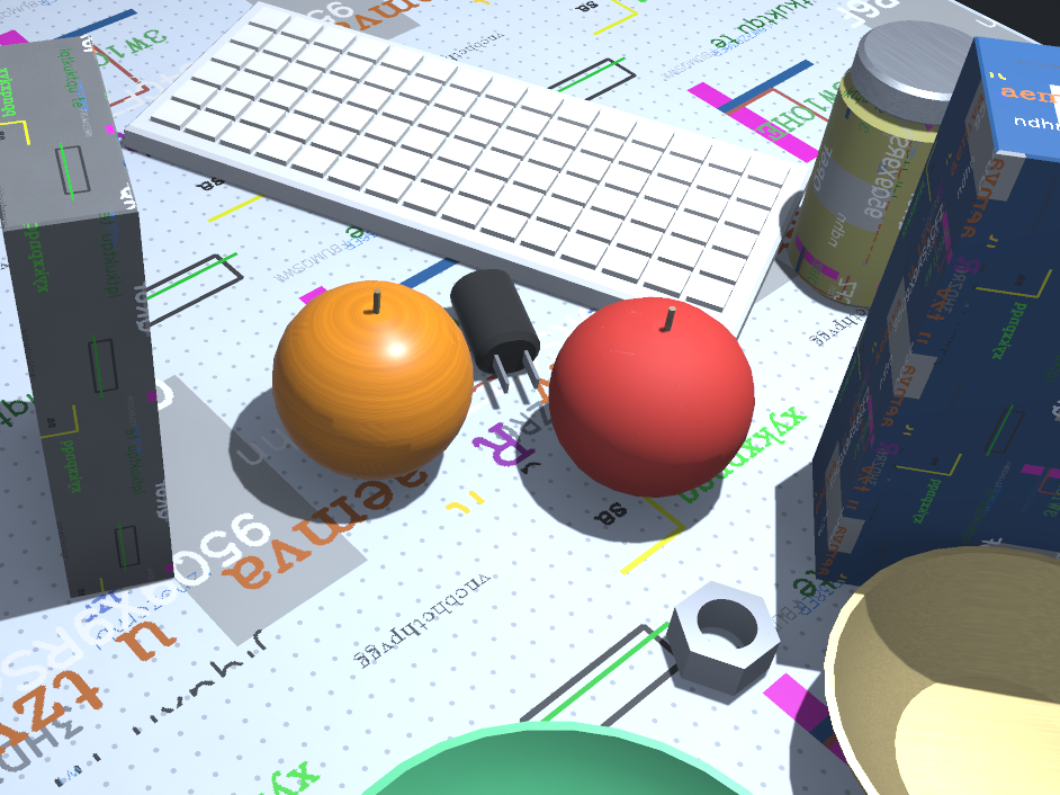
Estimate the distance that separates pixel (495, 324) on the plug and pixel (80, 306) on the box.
216mm

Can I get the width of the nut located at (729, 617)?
36mm

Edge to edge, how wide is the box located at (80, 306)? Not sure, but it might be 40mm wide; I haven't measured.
37mm

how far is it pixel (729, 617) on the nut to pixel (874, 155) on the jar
202mm

